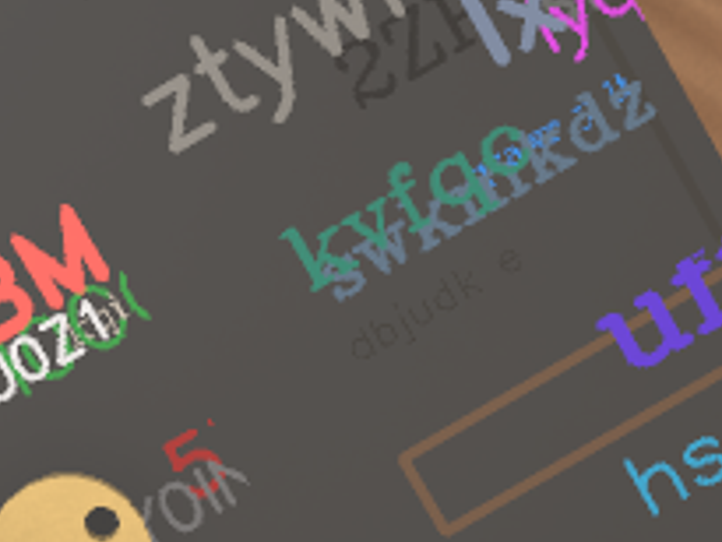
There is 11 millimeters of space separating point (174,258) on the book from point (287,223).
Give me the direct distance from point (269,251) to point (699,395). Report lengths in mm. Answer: 43 millimeters.
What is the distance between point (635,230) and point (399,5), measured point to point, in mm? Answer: 30 millimeters.
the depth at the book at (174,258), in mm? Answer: 115 millimeters.
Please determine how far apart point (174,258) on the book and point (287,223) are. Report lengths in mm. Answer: 11 millimeters.
